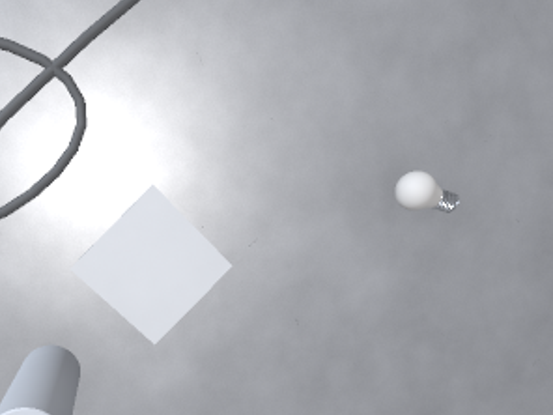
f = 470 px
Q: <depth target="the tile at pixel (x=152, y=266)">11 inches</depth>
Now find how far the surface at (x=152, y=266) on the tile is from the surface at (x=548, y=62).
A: 11.8 inches
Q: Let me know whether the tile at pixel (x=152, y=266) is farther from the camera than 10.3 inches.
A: yes
